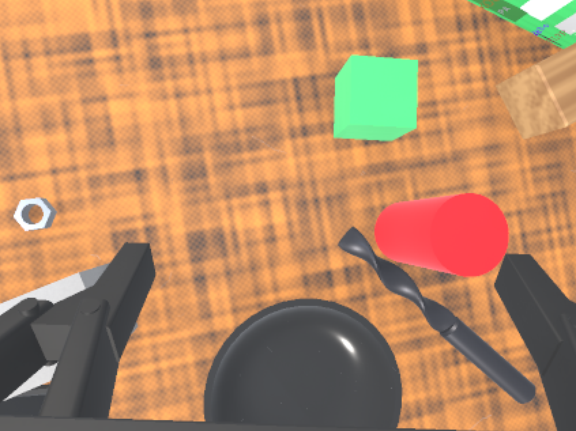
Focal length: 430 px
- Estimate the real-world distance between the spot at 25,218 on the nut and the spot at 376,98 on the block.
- approx 156 mm
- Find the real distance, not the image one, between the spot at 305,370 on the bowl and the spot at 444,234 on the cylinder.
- Close to 92 mm.
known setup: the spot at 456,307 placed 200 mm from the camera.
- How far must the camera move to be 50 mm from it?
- Going by the figure you gave, it's 150 mm.
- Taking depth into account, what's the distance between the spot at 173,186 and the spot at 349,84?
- Straight line: 84 mm.
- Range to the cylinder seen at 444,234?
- That's 141 mm.
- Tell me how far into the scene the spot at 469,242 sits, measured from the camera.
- The camera is 142 mm from the spot at 469,242.
